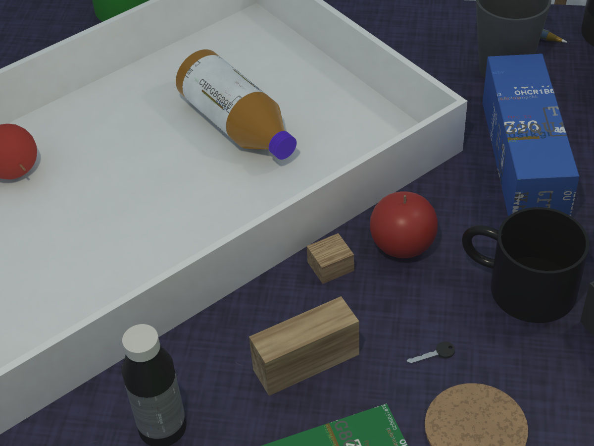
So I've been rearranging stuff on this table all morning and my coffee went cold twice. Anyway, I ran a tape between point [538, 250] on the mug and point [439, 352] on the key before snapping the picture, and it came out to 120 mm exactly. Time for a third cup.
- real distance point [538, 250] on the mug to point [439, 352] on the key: 120 mm
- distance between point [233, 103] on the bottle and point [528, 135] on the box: 244 mm
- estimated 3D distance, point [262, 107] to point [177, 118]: 102 mm
